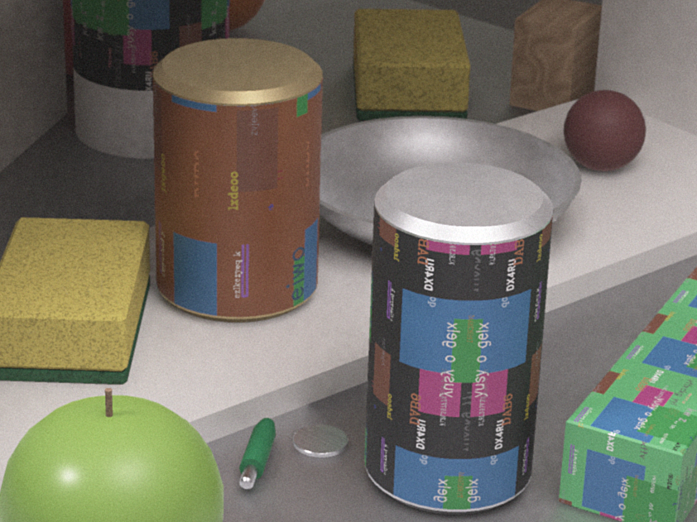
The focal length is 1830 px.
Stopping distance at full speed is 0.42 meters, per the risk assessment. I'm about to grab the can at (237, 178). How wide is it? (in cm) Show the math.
Depth ≈ 80.1 cm
Endpoints: (155, 180), (319, 180)
Apparent span = 319 - 155 = 164 px
True span = depth * apparent span / focal length = 80.1 * 164 / 1830 = 7.2 cm
